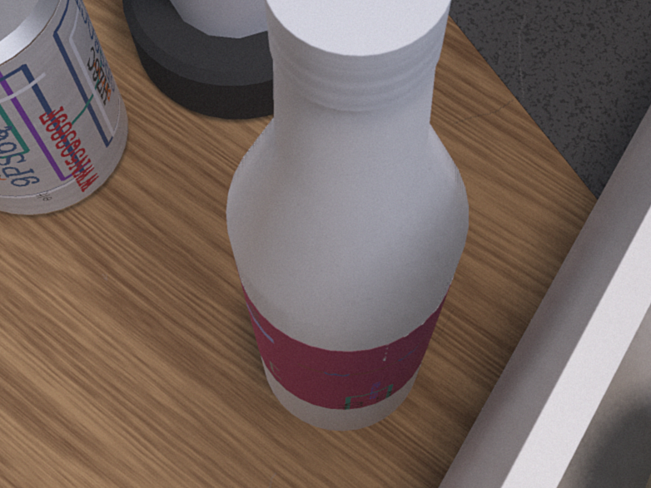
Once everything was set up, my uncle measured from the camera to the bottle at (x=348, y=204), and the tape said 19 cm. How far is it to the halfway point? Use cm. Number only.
9.5
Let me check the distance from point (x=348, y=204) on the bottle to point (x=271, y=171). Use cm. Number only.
1.9
